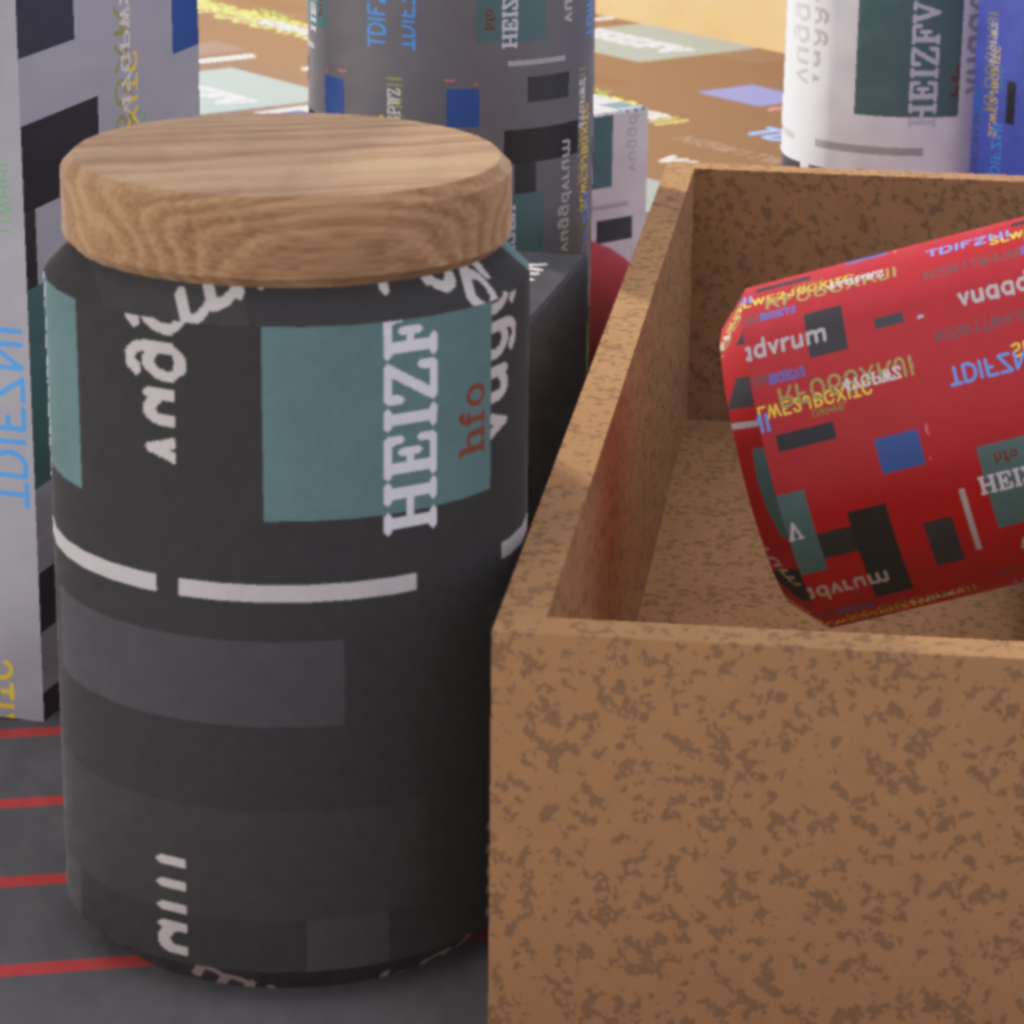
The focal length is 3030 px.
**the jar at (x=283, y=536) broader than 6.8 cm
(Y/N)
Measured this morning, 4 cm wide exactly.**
N

